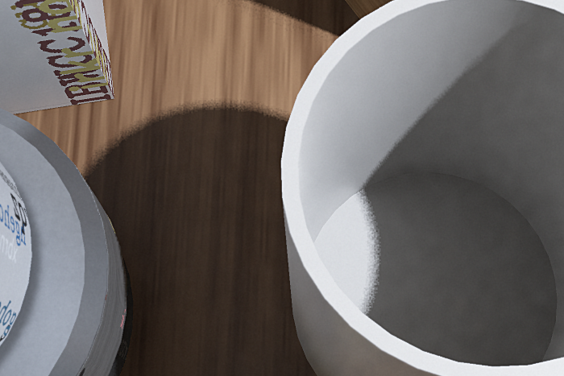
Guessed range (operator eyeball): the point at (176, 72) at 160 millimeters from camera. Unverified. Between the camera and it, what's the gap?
323 millimeters.
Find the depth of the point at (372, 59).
217 millimeters.
